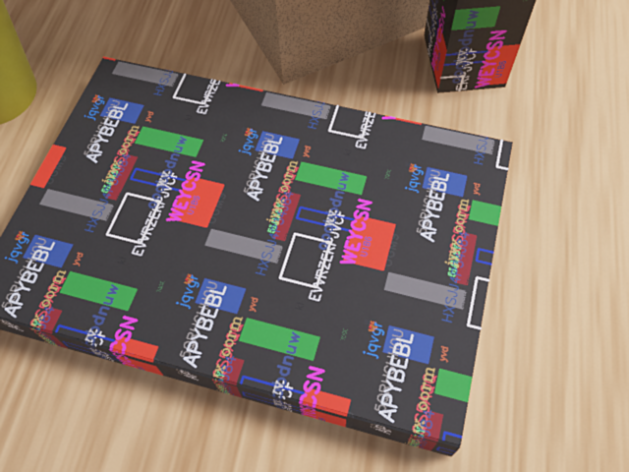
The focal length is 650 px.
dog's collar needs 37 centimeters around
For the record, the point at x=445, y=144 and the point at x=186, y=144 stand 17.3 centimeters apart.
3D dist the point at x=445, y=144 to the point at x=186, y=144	17.3 centimeters
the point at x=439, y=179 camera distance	41.9 centimeters
